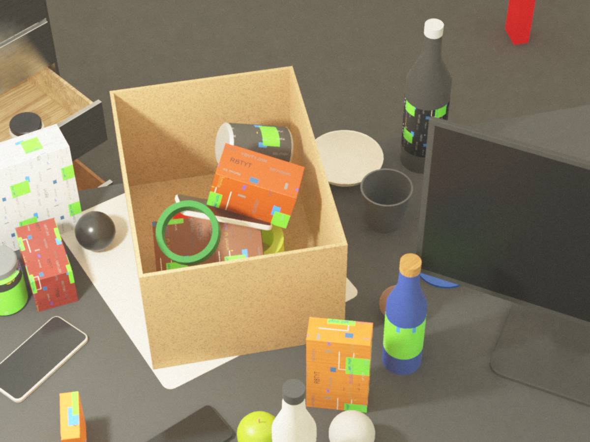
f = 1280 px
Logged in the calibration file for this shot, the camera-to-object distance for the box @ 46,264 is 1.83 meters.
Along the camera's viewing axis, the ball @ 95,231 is 1.89 meters out.
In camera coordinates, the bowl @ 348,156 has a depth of 2.07 meters.
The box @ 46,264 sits 1.83 meters from the camera.
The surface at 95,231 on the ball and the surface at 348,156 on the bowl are 0.44 meters apart.
